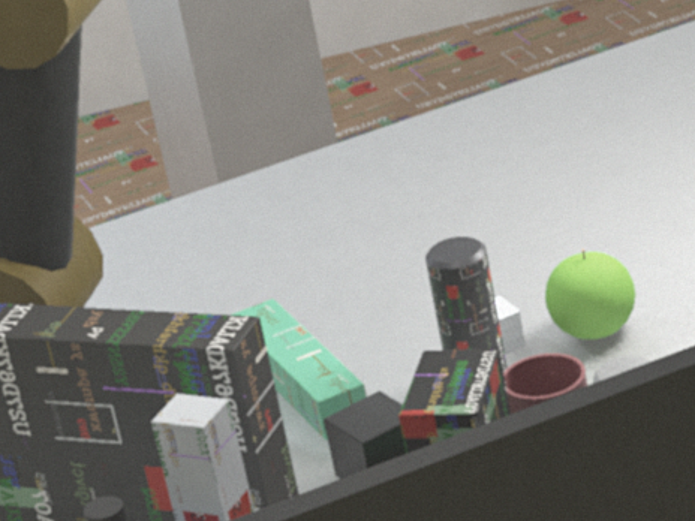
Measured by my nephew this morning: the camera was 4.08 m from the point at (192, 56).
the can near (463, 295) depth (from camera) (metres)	2.5
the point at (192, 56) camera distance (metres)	4.08
